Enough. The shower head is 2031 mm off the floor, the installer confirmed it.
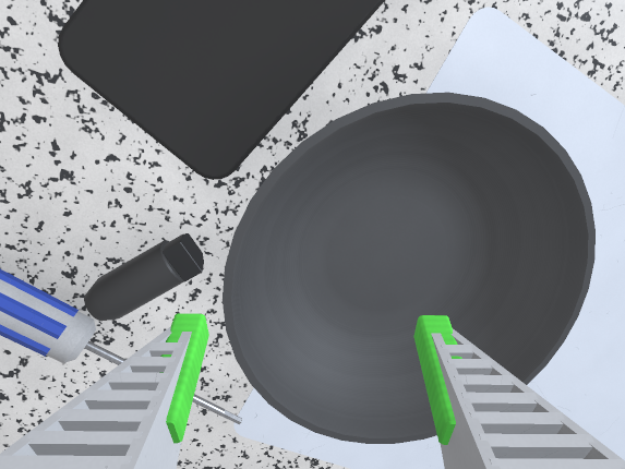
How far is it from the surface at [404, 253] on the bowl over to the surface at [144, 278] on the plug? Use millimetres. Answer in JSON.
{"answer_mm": 108}
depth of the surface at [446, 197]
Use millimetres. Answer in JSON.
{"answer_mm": 183}
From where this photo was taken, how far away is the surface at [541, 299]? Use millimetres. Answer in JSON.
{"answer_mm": 180}
